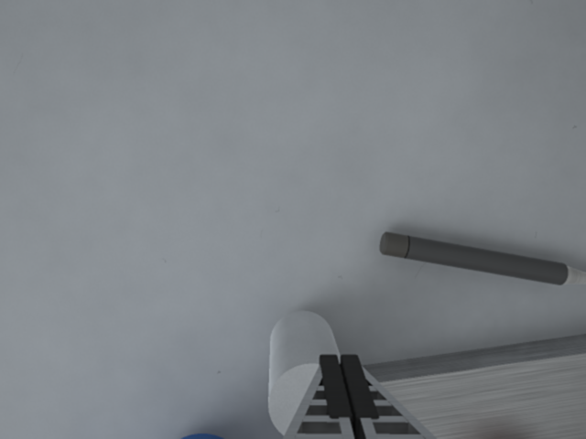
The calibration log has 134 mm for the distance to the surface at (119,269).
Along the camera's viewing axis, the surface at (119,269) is 134 mm out.
